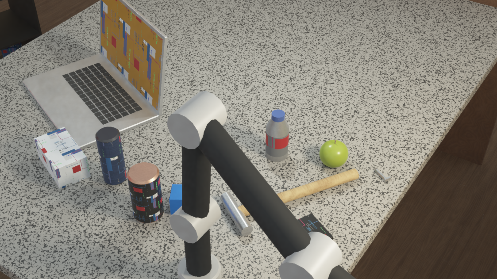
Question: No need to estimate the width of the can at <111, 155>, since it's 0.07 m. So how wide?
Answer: 0.07 m

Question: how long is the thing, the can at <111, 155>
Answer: roughly 0.19 m

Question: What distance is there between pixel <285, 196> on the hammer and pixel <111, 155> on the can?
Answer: roughly 0.53 m

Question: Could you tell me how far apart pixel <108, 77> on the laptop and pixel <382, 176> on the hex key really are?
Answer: roughly 1.06 m

